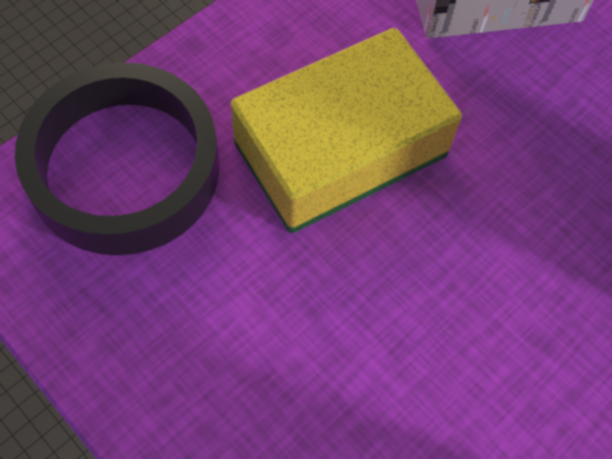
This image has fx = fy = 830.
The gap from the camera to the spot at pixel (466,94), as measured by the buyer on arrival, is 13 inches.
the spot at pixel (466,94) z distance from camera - 13 inches
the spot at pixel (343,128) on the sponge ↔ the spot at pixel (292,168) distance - 1 inch
